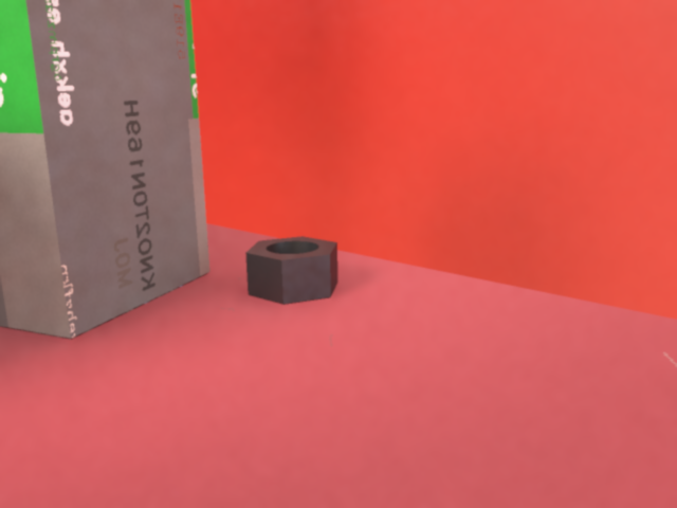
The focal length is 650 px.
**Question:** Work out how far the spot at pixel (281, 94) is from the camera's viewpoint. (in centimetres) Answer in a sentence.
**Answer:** Along the camera's viewing axis, the spot at pixel (281, 94) is 60.1 cm out.

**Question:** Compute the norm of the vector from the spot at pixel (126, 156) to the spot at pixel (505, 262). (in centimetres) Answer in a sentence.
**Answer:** Going straight from the spot at pixel (126, 156) to the spot at pixel (505, 262) covers 35.9 cm.

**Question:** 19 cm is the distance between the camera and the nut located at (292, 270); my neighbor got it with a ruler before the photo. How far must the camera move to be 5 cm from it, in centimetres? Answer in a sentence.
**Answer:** That comes to 14 cm.

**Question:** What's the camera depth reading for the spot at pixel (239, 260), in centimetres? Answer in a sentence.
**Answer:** Seen from the camera, the spot at pixel (239, 260) lies at a depth of 24 cm.

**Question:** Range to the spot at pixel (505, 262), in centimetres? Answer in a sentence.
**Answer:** The spot at pixel (505, 262) sits 49.2 cm from the camera.

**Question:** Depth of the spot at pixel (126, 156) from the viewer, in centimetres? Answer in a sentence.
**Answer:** In camera coordinates, the spot at pixel (126, 156) has a depth of 18.1 cm.

